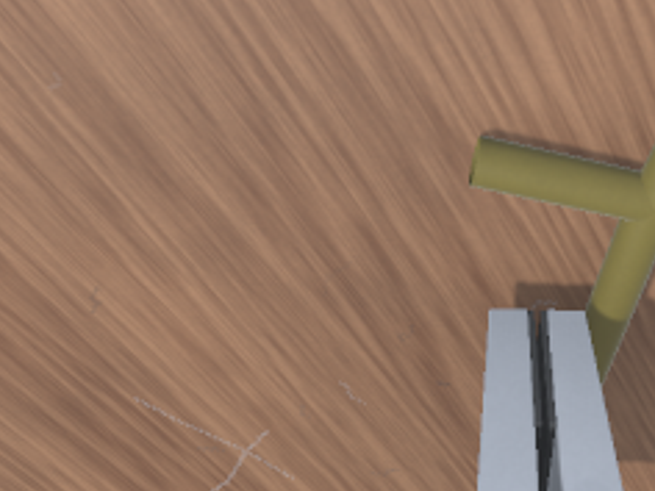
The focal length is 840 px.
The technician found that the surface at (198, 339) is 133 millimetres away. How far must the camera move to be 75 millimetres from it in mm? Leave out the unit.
58
